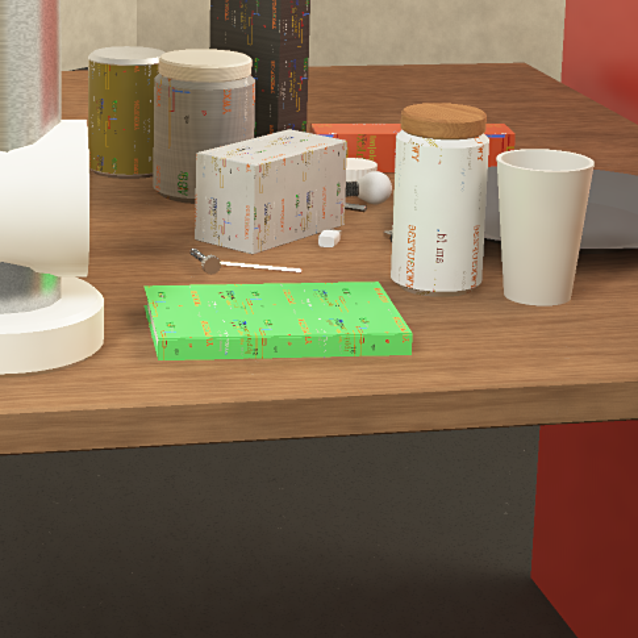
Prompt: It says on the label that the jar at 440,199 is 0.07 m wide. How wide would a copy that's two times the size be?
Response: 0.14 m

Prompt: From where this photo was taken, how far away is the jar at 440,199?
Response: 1.5 m

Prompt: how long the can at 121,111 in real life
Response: 0.13 m

